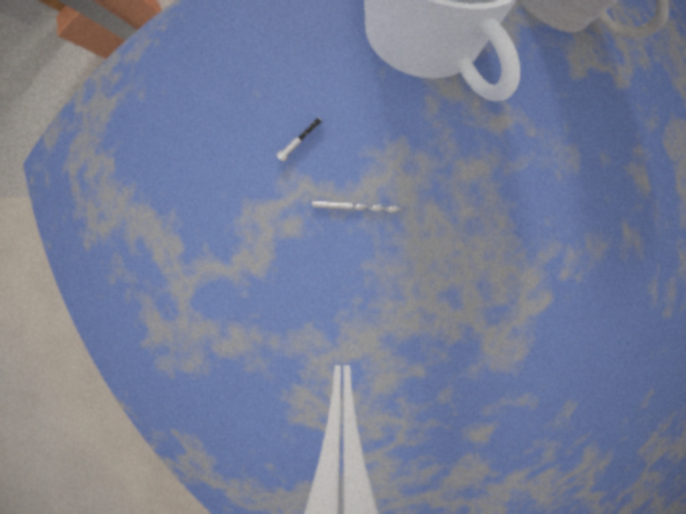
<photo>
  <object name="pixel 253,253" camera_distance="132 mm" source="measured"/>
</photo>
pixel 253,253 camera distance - 132 mm.
